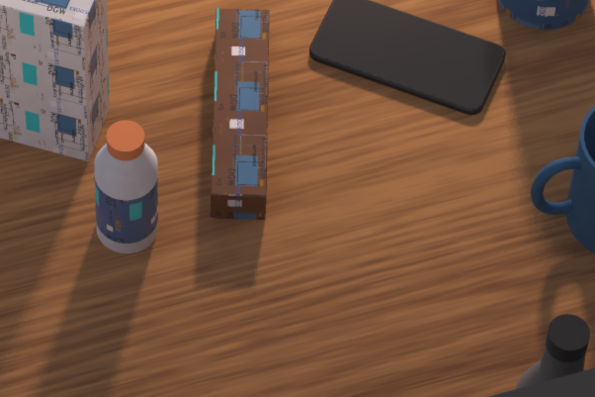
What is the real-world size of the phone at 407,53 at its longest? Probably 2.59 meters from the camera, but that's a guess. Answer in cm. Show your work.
Distance: about 259.1 cm
Opposite edges: (321, 23), (493, 83)
Size in the image = sqrt((493 - 321)^2 + (83 - 23)^2) = 182 px
Focal length: about 3050 px
Real size = distance * size in the image / focal length = 259.1 * 182 / 3050 = 15.5 cm
